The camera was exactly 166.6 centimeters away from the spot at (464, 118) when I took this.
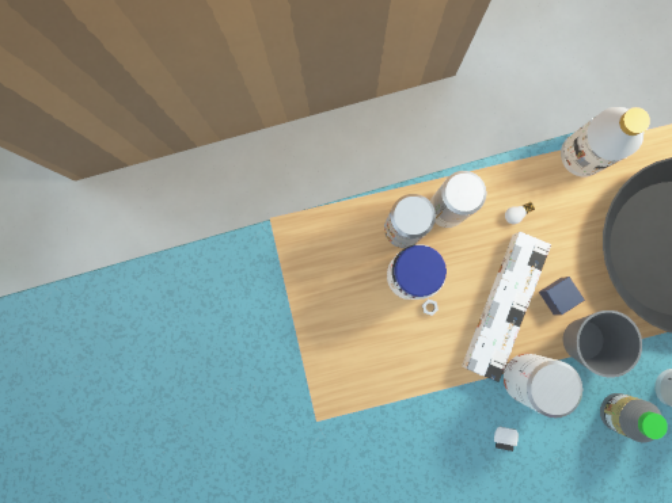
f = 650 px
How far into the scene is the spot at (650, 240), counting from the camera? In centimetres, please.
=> 87.5 centimeters
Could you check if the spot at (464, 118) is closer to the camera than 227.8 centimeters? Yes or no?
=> Yes
